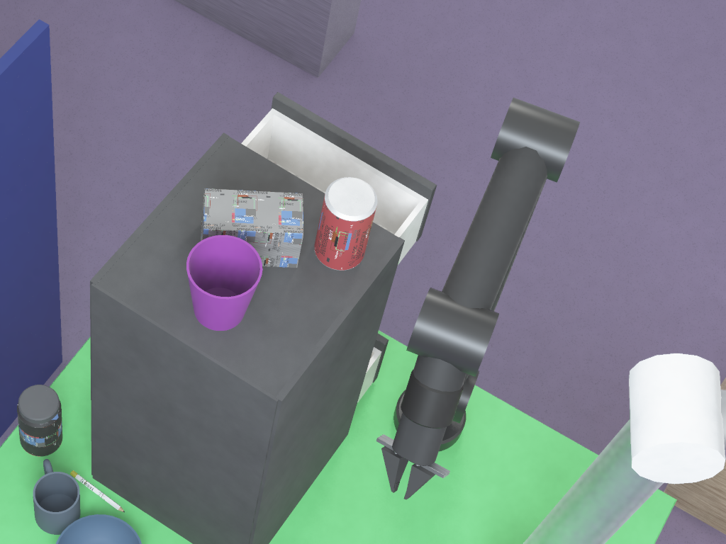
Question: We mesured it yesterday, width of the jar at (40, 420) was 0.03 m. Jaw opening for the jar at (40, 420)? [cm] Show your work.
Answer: Real size = 3.0 cm (as stated)
There's nothing to calculate: the width is 3.0 cm.
